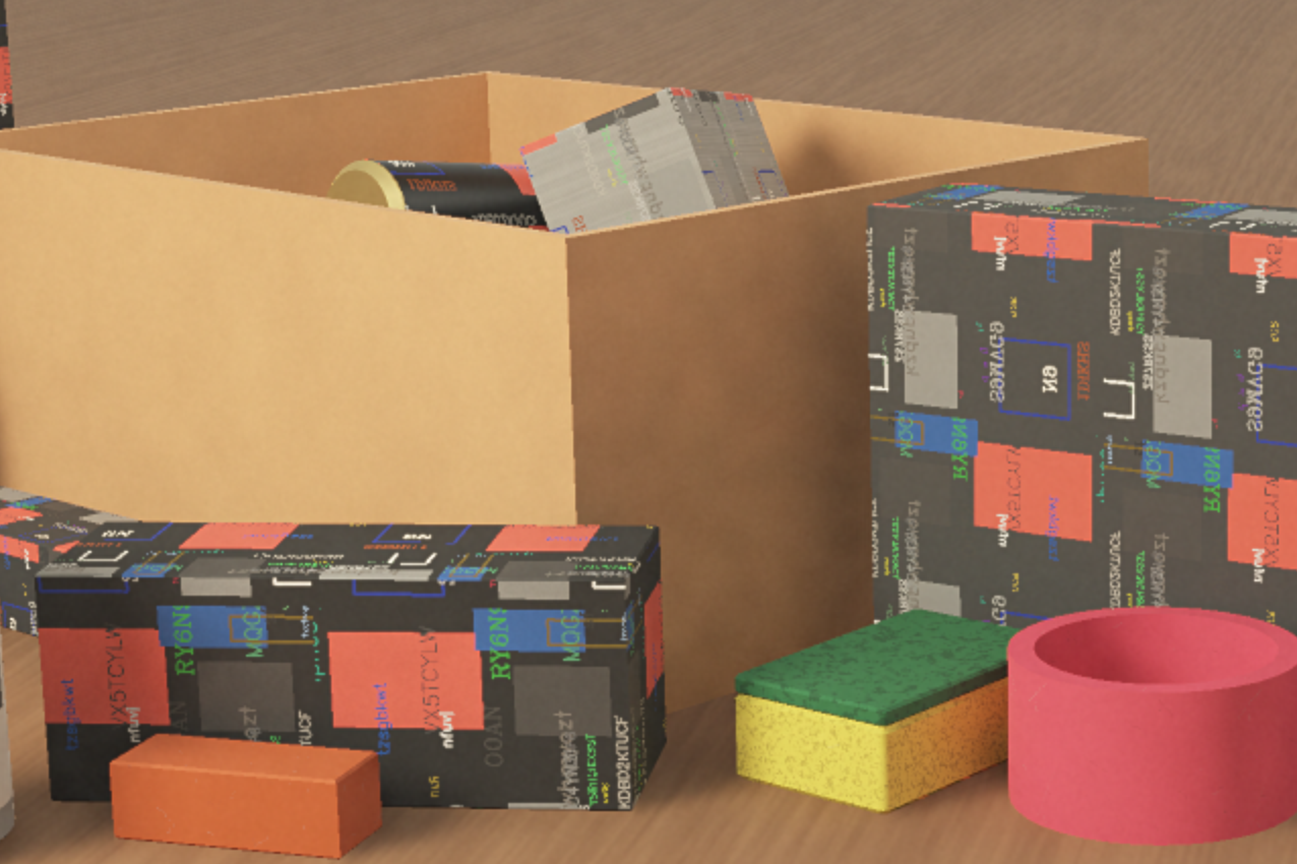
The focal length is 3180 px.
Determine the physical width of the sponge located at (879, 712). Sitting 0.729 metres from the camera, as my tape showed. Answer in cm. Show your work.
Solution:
Depth = 72.9 cm, as given
Opposite edges: (738, 770), (1007, 672)
Size in pixels = sqrt((1007 - 738)^2 + (770 - 672)^2) = 286 px
True size = depth * size in pixels / focal length = 72.9 * 286 / 3180 = 6.6 cm
